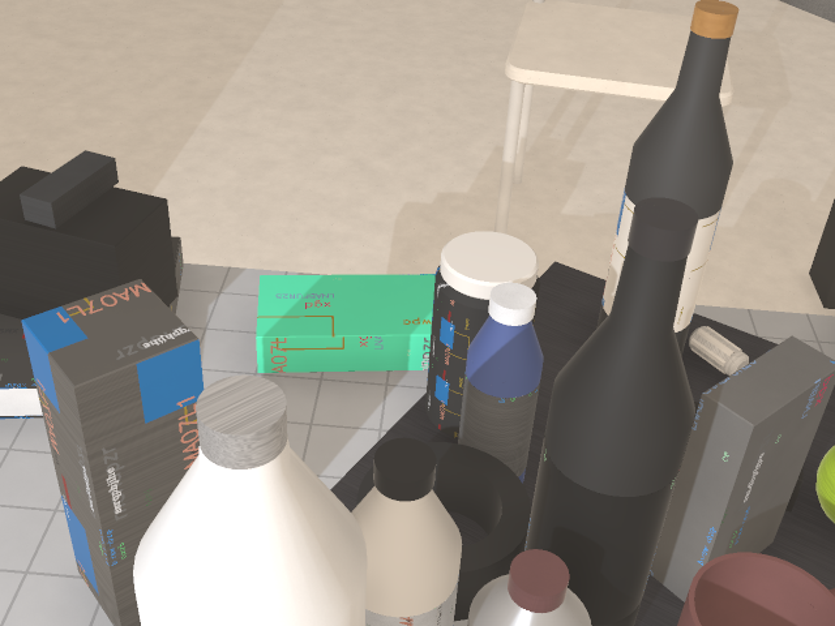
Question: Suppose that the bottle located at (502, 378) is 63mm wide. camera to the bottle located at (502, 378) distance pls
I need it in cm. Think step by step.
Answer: Physical size ≈ 6.3 cm (given)
Endpoints: (465, 374), (537, 386)
Size in the image = sqrt((537 - 465)^2 + (386 - 374)^2) = 73 px
Focal length ≈ 1010 px
Depth = focal length * physical size / size in the image = 1010 * 6.3 / 73 = 87.2 cm
